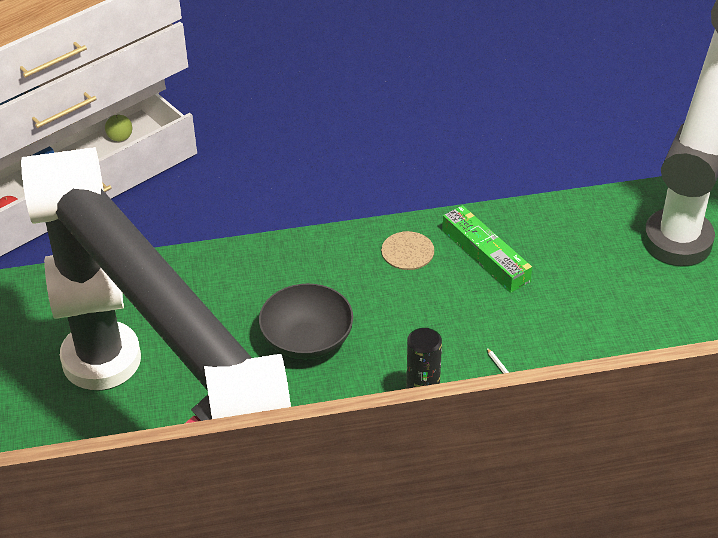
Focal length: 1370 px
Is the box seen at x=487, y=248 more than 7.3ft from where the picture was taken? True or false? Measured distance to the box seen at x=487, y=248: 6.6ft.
False.

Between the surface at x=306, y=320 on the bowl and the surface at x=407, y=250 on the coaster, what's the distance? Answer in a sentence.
I get 0.7ft.

